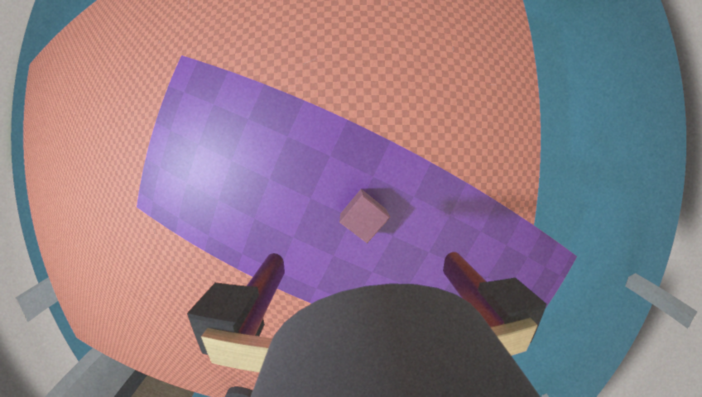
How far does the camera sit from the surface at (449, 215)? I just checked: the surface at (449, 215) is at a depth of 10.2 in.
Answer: 10.2 in.
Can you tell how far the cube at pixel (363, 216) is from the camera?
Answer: 8.8 in.
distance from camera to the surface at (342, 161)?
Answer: 9.7 in.
